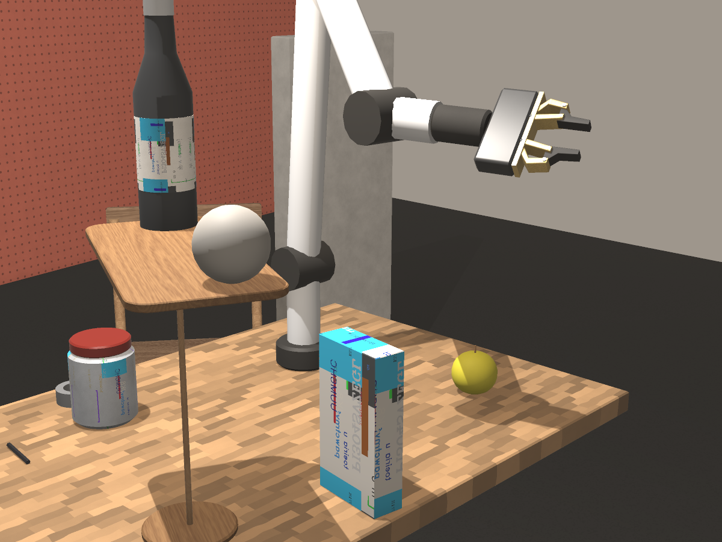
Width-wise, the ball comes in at 65 mm.
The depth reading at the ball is 842 mm.
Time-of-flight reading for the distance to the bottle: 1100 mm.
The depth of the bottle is 1100 mm.
